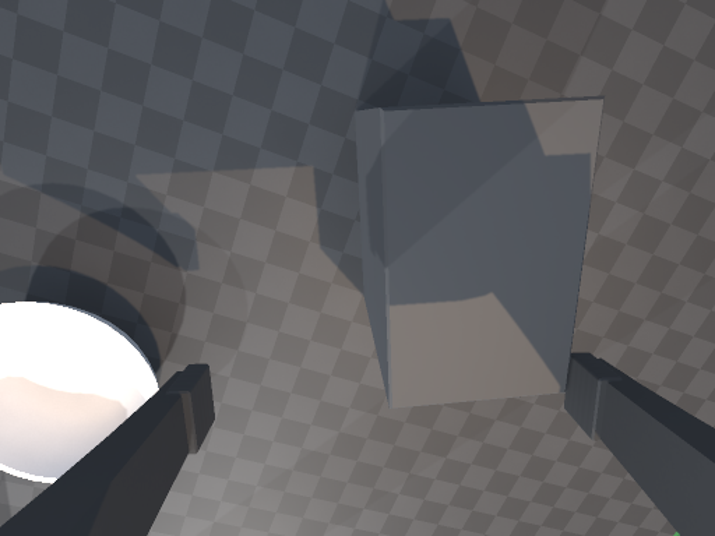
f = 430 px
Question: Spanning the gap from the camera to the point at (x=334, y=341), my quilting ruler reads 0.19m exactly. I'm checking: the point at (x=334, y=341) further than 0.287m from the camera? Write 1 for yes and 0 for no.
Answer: 0

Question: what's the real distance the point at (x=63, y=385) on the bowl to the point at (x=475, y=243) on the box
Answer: 0.183m

